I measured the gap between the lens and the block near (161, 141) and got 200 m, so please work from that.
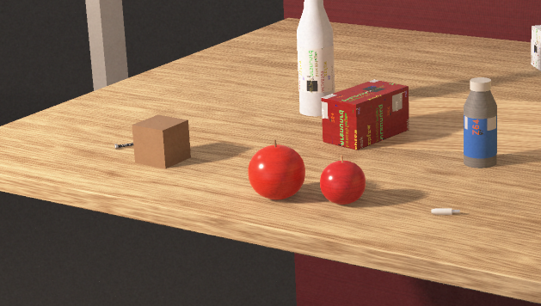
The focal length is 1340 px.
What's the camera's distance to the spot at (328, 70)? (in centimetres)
221 cm
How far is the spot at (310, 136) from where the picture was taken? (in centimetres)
212 cm
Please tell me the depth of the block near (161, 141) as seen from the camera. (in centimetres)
I think there's been a mix-up: it looks like 199 cm, not 200 m.
